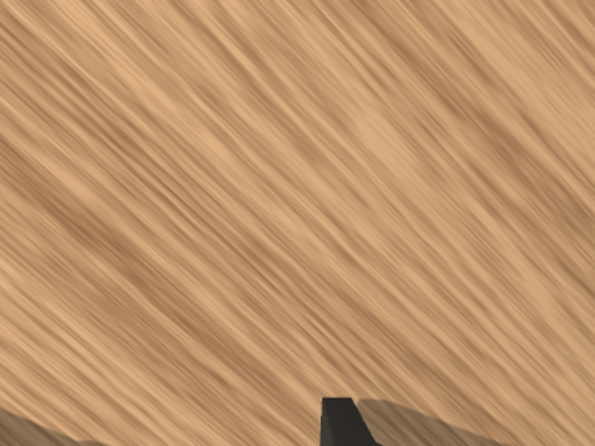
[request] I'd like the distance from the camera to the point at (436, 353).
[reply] 15 centimeters.
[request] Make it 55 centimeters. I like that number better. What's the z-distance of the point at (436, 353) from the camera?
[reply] 15 centimeters.
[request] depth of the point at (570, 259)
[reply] 14.9 centimeters.
